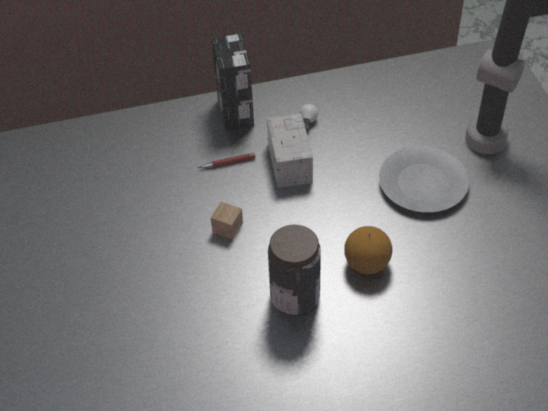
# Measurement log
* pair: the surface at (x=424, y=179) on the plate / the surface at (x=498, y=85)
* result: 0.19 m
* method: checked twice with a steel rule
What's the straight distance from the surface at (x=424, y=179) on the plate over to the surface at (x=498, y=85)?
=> 0.19 m.
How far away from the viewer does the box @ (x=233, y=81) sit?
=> 1.47 m.
